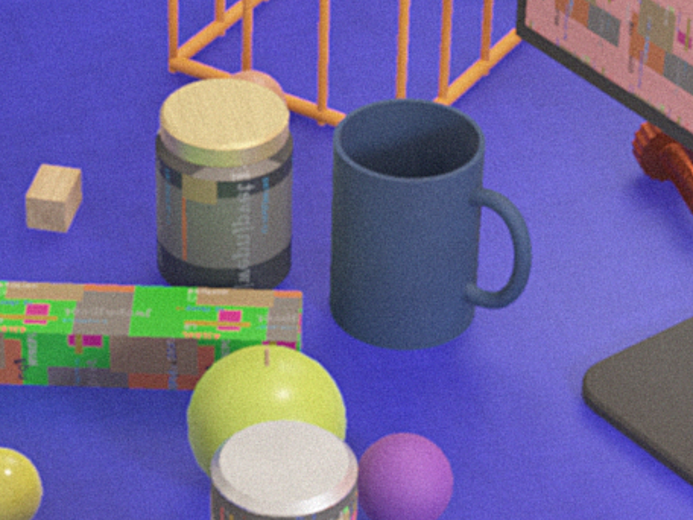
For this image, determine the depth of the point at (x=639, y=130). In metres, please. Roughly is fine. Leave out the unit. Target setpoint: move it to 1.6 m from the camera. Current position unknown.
1.8
